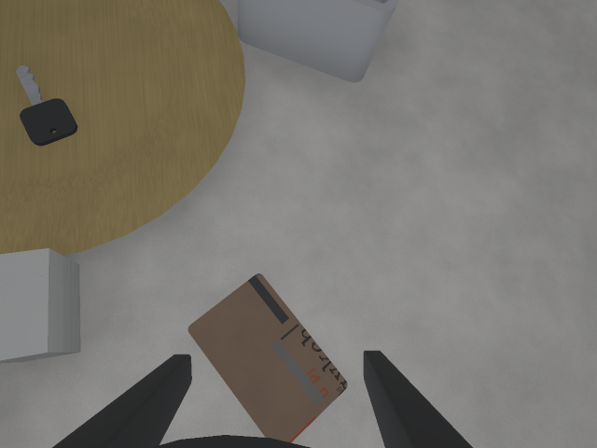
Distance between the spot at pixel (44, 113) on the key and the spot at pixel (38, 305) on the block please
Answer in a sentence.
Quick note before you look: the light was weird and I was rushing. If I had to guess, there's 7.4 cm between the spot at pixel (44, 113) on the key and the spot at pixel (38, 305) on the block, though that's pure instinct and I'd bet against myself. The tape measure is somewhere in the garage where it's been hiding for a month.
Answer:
As the crow flies, the spot at pixel (44, 113) on the key to the spot at pixel (38, 305) on the block is 13.2 cm.
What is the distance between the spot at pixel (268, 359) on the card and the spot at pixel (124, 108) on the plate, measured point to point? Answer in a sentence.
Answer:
Measured point to point, the spot at pixel (268, 359) on the card and the spot at pixel (124, 108) on the plate are 18.8 cm apart.
